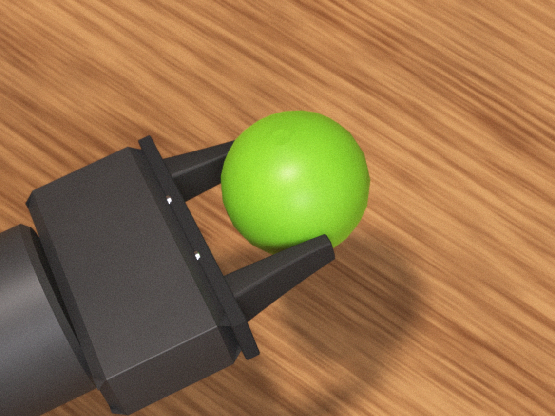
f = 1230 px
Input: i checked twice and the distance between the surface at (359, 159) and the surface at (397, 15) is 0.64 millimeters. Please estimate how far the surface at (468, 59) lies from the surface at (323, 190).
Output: 198 millimeters
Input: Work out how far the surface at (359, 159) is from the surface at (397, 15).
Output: 0.64 millimeters can't be right. It looks like about 185 millimeters.
